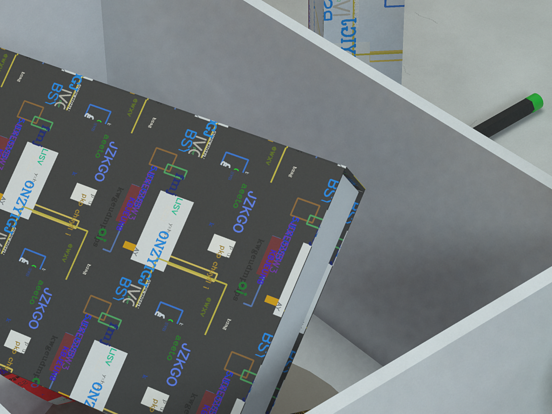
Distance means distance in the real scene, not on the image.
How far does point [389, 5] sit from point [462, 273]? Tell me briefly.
Looks like 6 inches.
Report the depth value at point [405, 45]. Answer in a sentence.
It's about 45.4 inches away.
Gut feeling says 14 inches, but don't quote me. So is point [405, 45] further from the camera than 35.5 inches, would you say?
yes
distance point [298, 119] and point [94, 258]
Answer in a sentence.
I get 6.5 inches.
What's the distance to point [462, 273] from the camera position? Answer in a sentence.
That's 32.2 inches.
